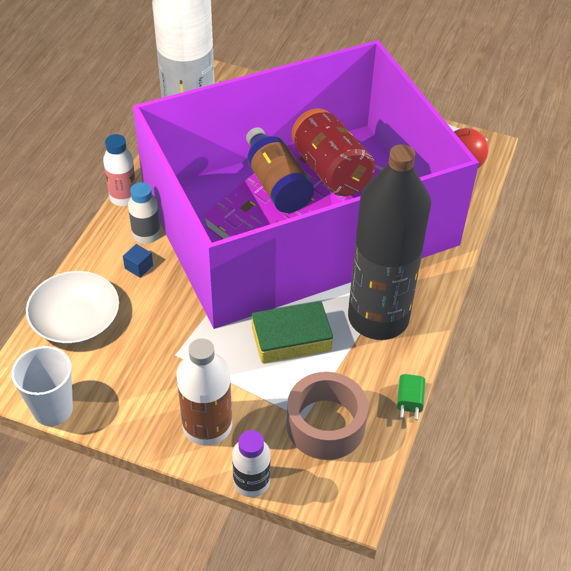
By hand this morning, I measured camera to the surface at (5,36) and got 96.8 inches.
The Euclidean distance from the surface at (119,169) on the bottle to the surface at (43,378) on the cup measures 10.3 inches.
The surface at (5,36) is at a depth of 96.8 inches.
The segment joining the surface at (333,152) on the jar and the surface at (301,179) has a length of 1.8 inches.
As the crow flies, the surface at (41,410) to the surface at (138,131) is 12.8 inches.
